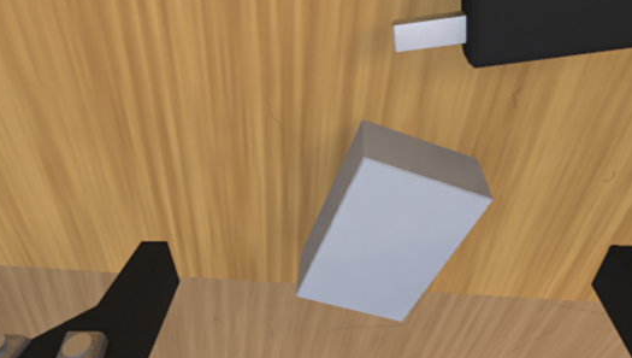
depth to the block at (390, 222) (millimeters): 121
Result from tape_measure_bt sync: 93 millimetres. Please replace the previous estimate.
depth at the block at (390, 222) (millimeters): 93
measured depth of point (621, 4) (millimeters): 66
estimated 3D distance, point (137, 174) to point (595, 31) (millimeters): 100
